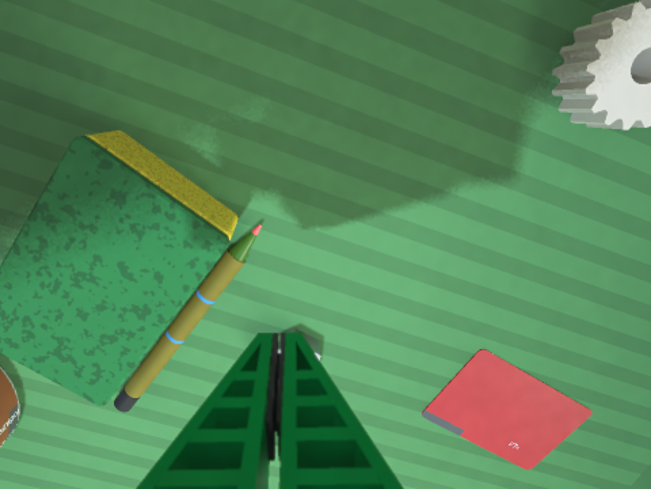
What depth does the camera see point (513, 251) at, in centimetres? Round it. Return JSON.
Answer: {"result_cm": 20}
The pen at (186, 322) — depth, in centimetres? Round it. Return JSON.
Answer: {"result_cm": 18}
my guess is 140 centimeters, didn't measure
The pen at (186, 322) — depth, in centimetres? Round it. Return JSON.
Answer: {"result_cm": 18}
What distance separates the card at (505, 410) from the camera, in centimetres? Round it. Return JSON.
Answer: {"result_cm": 23}
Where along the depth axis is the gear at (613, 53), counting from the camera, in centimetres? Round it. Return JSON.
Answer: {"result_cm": 15}
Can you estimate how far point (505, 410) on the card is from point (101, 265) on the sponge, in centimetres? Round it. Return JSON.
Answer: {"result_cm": 23}
